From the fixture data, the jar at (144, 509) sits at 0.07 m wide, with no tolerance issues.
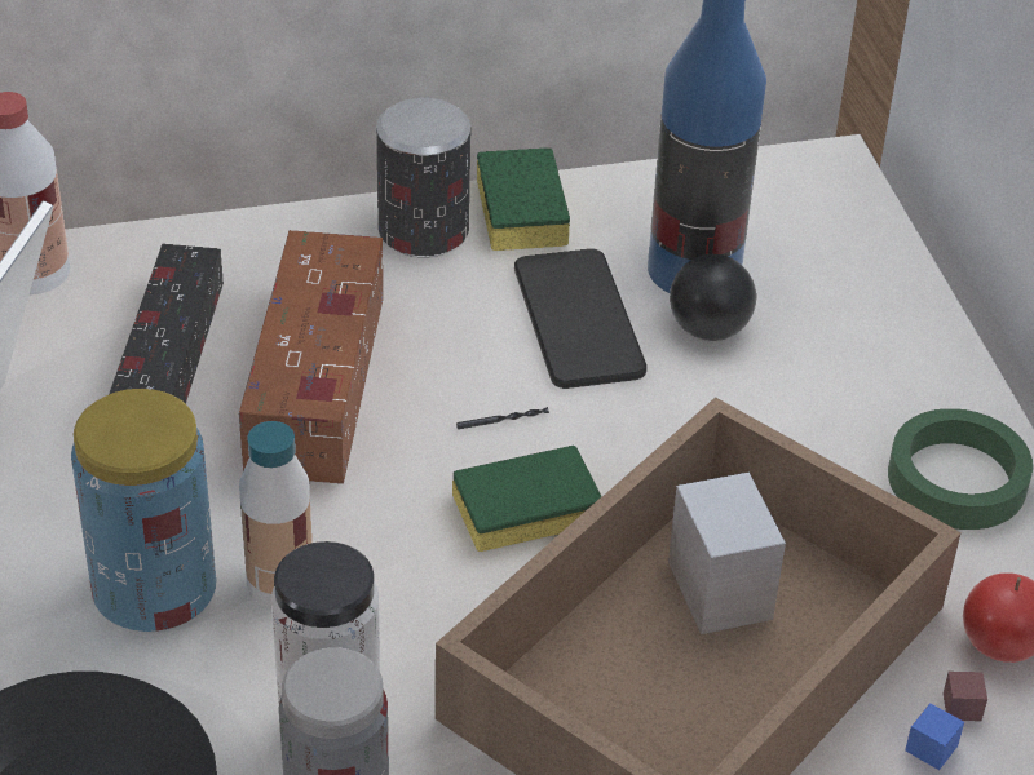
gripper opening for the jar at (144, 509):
0.07 m
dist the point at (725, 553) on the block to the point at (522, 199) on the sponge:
0.39 m
